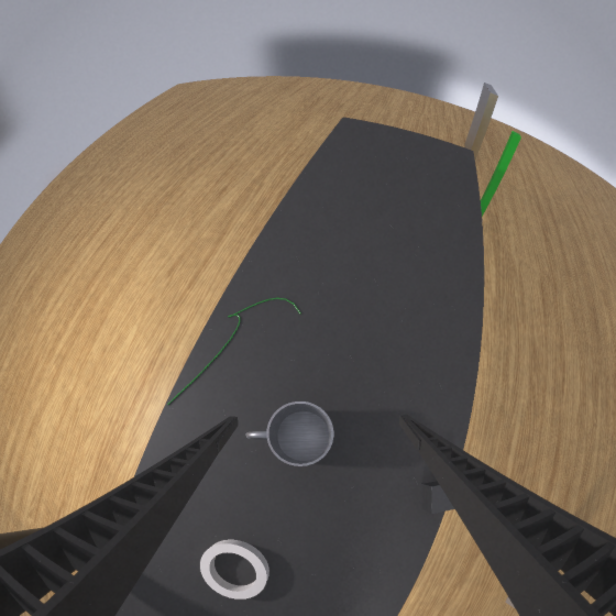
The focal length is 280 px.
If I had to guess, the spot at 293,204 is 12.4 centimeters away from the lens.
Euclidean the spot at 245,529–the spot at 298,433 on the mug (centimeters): 18.7
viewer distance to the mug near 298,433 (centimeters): 41.6
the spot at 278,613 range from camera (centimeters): 26.3
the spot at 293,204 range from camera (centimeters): 66.6
